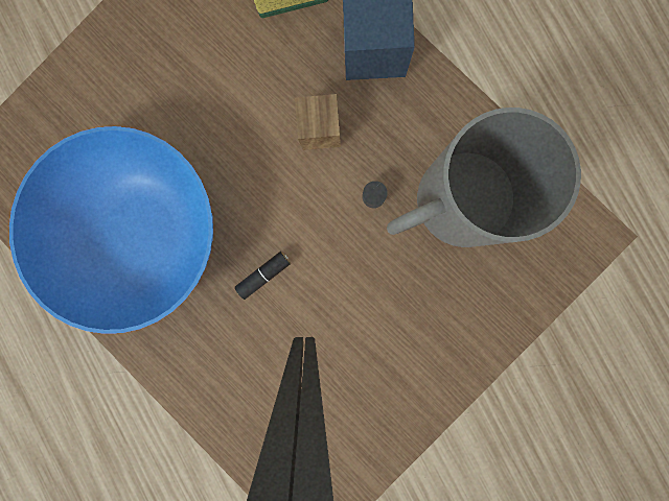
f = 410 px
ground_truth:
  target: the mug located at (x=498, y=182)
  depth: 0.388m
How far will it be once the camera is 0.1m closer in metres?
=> That would be 0.288m.
